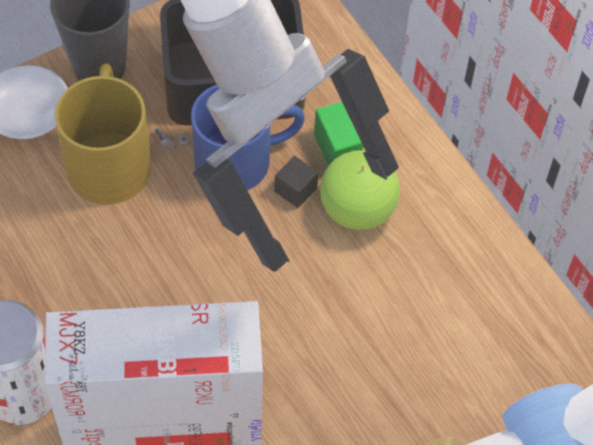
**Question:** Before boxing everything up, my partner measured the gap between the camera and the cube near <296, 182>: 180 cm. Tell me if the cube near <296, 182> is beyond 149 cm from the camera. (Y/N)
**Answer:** Y.

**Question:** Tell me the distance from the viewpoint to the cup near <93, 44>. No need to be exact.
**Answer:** 181 cm.

